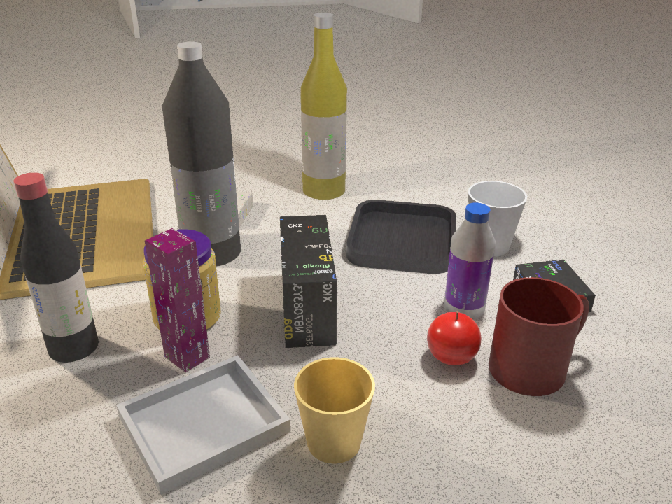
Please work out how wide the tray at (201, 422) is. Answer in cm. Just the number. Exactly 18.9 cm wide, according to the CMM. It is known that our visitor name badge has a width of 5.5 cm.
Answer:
18.9
